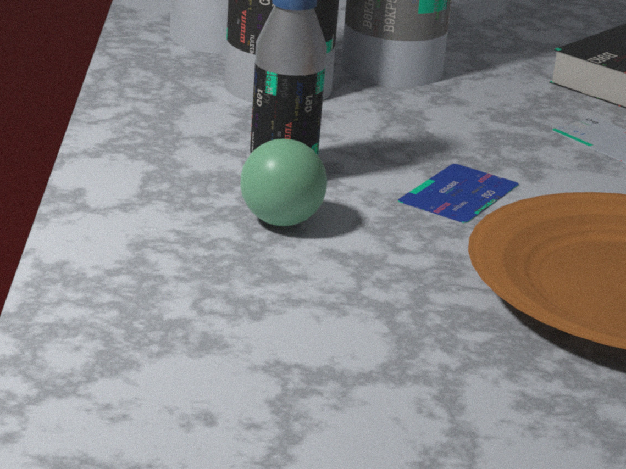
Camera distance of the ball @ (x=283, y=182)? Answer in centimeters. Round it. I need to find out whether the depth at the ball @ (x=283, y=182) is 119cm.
91cm.
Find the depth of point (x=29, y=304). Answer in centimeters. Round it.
83cm.
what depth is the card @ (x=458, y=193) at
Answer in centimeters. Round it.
101cm.
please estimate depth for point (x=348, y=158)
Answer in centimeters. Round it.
106cm.
